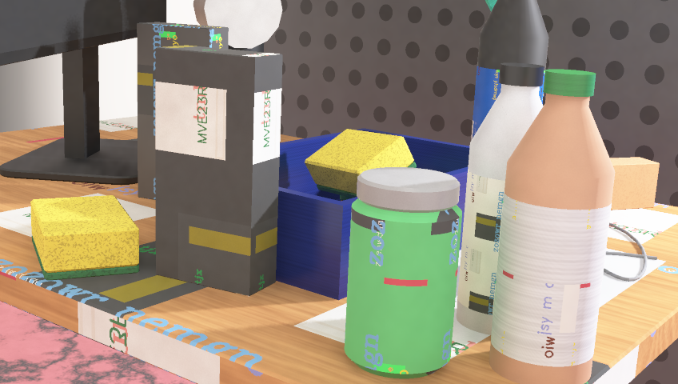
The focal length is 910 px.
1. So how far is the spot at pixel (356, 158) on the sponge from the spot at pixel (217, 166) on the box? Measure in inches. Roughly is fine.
Just about 7 inches.
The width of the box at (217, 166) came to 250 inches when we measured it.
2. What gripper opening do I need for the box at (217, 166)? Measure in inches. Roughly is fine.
About 4 inches, going by the photo. Is 250 inches a typo?
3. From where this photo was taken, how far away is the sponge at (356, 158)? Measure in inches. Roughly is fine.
The depth is 33 inches.
